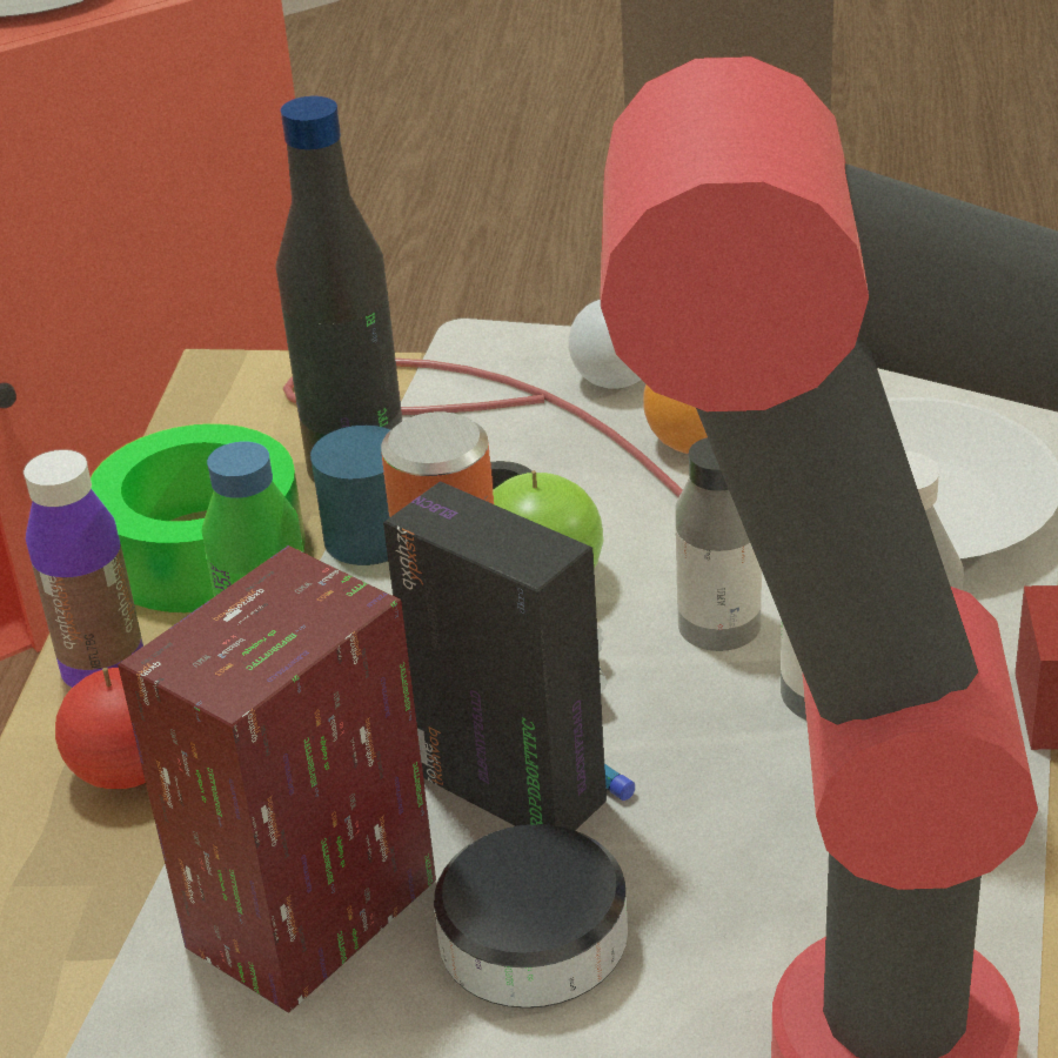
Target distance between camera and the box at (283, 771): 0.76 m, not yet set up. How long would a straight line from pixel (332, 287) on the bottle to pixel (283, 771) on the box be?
0.376 m
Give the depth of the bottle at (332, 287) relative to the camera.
1.132 m
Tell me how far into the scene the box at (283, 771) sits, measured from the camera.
0.837 m
